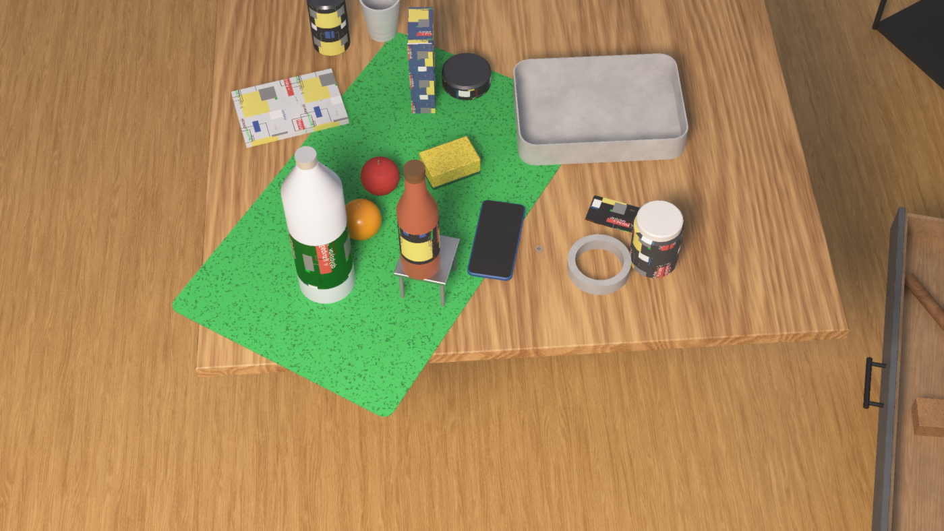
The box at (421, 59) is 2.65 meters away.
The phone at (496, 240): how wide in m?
0.08 meters
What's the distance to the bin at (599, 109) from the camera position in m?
2.78 meters
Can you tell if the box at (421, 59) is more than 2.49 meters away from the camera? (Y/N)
Y
